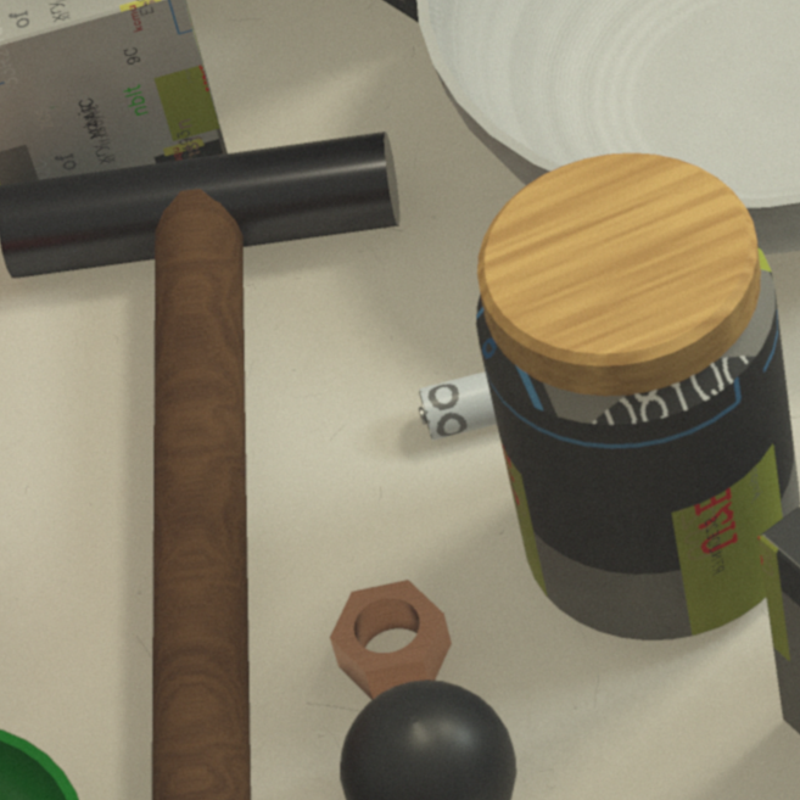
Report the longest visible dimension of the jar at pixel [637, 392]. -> Approx. 0.126 m
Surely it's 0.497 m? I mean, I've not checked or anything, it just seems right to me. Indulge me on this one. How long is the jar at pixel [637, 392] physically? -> Approx. 0.126 m
